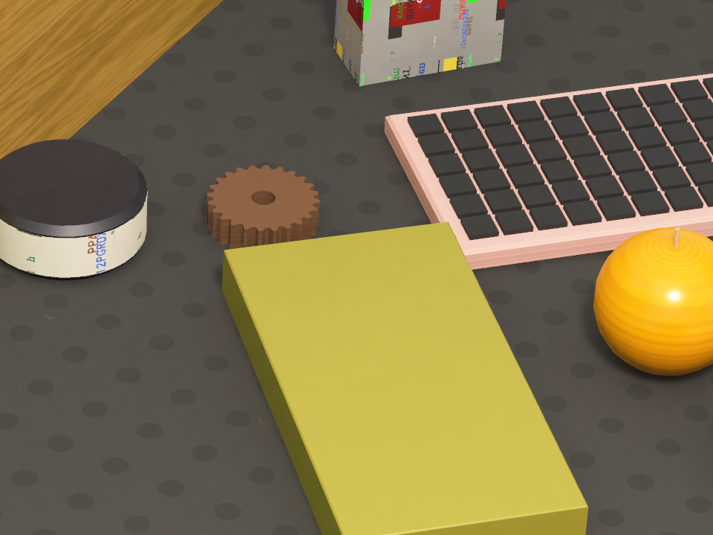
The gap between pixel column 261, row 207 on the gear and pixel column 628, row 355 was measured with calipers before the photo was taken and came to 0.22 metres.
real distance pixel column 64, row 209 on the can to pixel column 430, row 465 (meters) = 0.26
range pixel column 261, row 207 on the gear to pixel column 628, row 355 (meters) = 0.22
